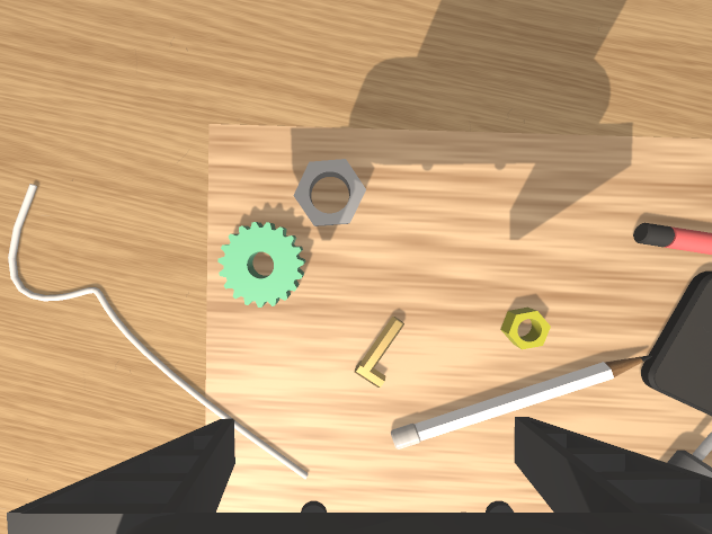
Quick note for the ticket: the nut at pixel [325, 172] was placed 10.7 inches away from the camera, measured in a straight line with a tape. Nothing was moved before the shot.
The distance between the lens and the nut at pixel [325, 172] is 10.7 inches.
